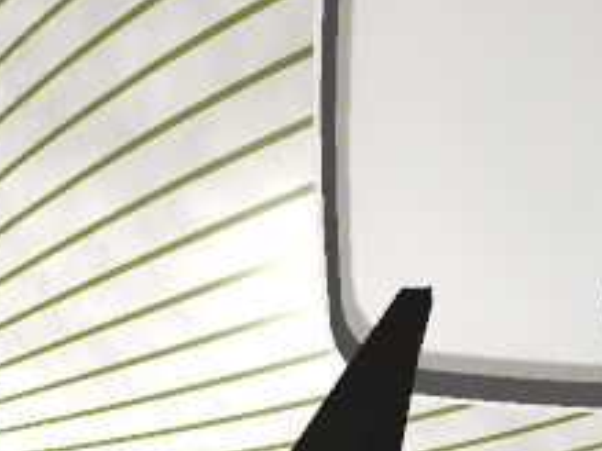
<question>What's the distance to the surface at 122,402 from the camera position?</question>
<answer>18.7 inches</answer>
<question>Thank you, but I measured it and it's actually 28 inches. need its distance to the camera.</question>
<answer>28 inches</answer>
